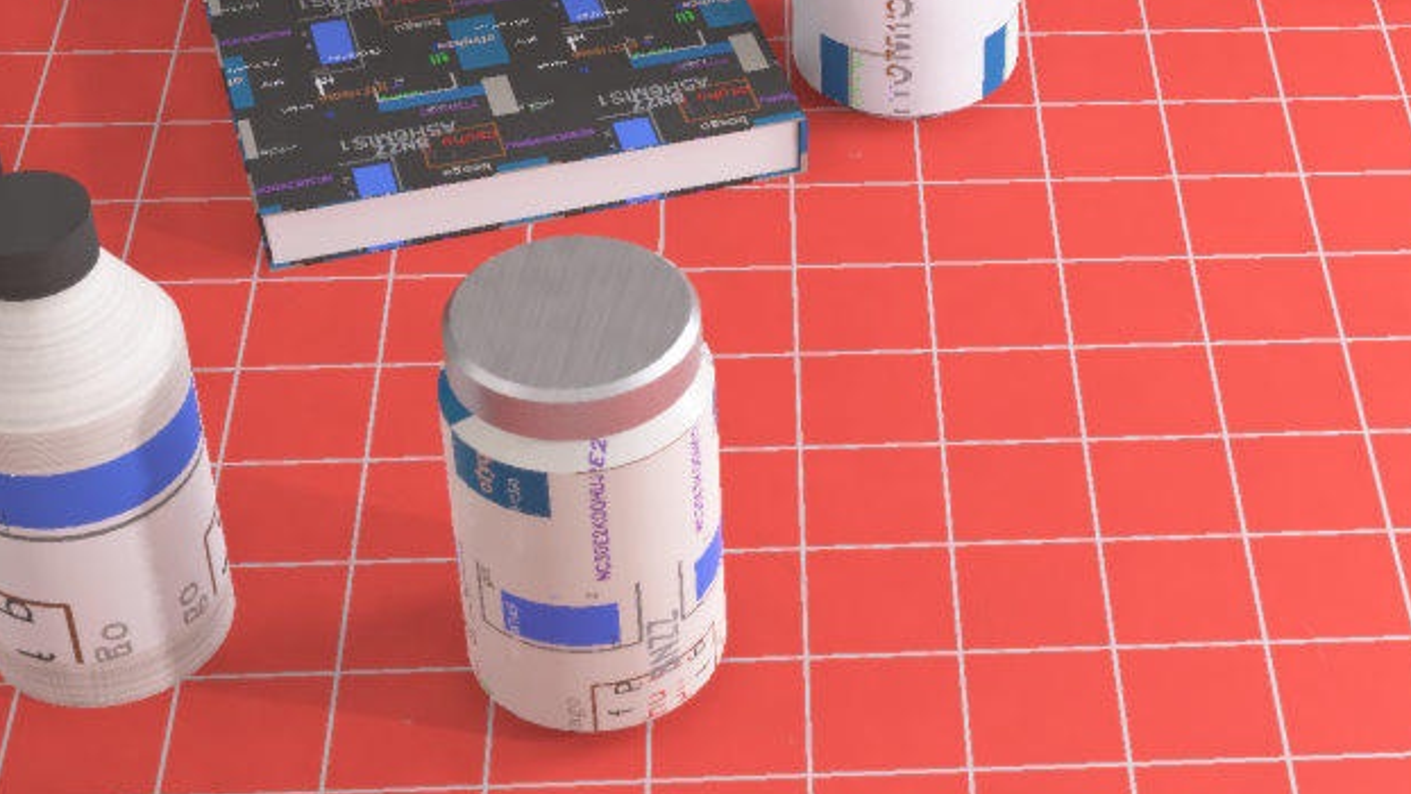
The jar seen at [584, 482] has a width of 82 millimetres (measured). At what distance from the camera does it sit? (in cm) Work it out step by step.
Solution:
Real span = 8.2 cm (as stated)
Edges: (449, 489), (719, 477)
Apparent span = sqrt((719 - 449)^2 + (489 - 477)^2) = 270 px
Focal length ≈ 2980 px
Depth = focal length * real span / apparent span = 2980 * 8.2 / 270 = 90.5 cm
